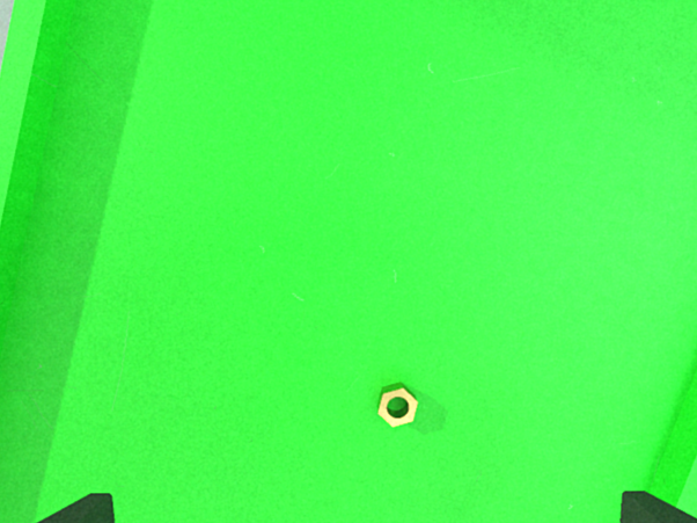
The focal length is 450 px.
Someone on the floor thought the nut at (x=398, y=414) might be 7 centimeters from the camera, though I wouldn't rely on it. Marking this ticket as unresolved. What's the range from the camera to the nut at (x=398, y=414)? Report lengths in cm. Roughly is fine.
13 centimeters
